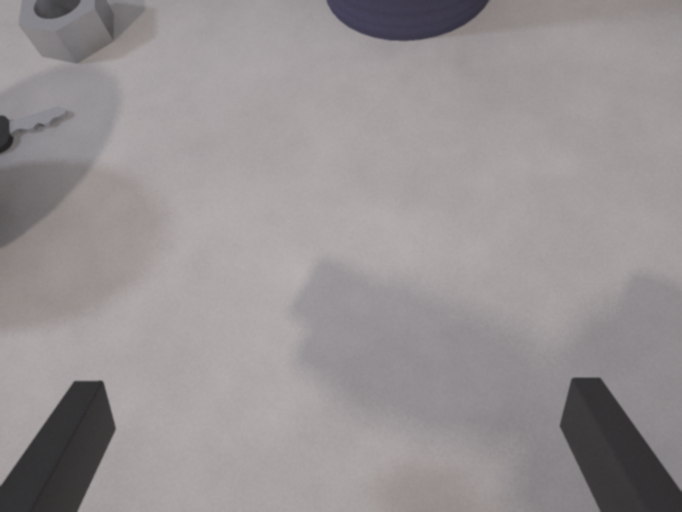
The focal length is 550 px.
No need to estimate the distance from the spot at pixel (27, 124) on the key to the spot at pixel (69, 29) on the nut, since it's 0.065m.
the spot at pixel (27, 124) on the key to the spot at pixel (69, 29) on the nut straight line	0.065m
